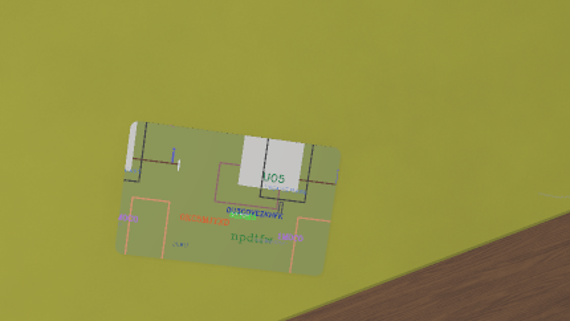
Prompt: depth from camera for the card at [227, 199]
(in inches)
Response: 10.1

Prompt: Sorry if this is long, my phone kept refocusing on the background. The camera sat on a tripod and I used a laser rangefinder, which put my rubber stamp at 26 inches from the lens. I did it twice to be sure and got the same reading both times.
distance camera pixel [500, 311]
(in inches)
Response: 41.9

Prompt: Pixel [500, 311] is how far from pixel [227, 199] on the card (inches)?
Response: 36.2

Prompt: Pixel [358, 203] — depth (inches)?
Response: 10.5

